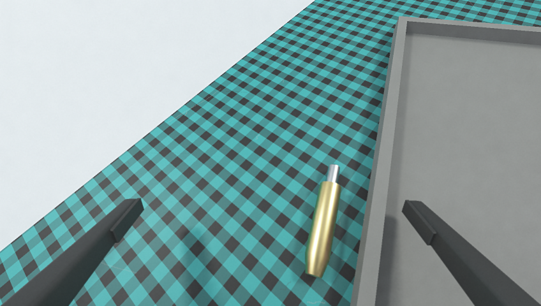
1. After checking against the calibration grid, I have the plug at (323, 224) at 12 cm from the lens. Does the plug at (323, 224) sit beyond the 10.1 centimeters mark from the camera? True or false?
True.
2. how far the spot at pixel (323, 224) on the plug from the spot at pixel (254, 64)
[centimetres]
16 centimeters.
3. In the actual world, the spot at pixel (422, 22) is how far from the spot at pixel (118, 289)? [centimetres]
29.7 centimeters.
